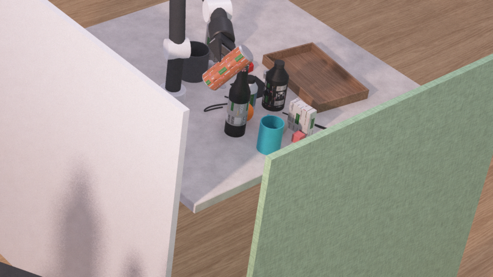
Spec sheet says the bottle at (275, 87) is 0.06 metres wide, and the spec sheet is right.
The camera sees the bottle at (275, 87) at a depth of 3.28 metres.
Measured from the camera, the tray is 3.48 metres away.
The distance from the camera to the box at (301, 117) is 3.22 metres.
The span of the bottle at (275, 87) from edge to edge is 0.06 metres.
